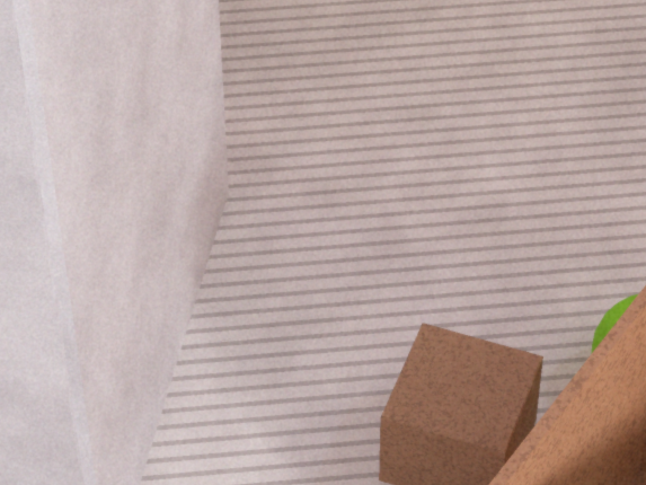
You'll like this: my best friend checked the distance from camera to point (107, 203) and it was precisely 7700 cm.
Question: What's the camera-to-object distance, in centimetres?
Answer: That 7700 cm doesn't fit this picture. I'd estimate 104 cm.

